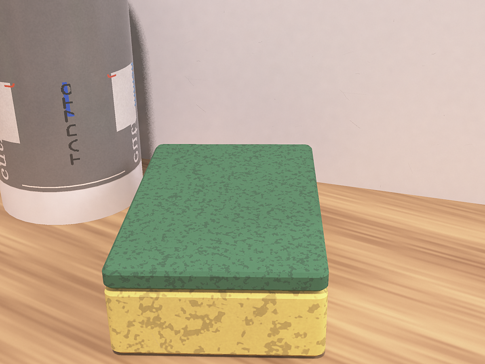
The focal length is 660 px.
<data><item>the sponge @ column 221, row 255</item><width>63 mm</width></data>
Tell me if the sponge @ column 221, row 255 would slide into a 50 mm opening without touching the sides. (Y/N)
N
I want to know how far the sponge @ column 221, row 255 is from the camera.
189 mm
